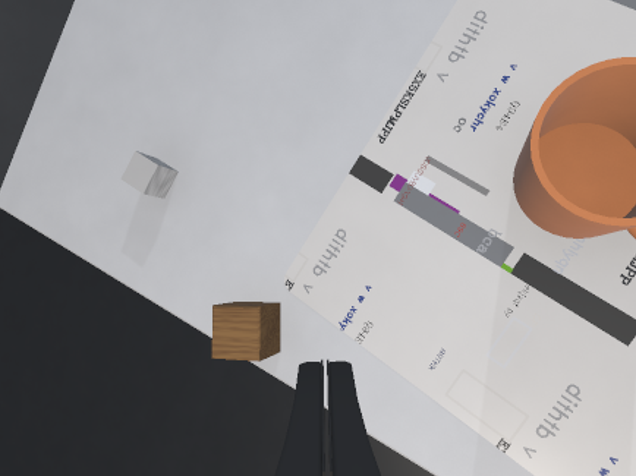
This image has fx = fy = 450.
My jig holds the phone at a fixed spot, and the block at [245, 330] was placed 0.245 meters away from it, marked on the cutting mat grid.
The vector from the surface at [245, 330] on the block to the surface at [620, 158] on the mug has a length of 0.21 meters.
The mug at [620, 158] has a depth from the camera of 0.213 meters.
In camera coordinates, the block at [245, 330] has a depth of 0.245 meters.
